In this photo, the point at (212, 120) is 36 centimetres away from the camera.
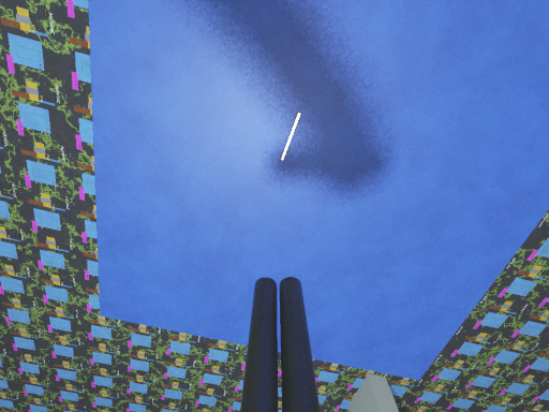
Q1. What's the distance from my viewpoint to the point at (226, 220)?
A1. 42.3 centimetres

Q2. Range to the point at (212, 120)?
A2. 36 centimetres

